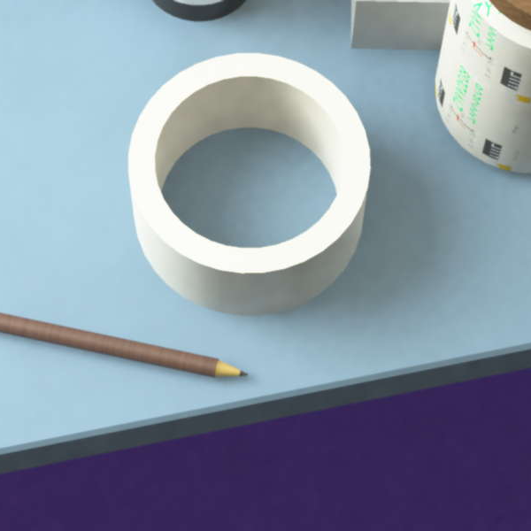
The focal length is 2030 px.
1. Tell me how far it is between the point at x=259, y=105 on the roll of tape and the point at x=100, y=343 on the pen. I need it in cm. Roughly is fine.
12cm
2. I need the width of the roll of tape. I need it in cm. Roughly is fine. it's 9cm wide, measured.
9cm
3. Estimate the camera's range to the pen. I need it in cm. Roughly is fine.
78cm
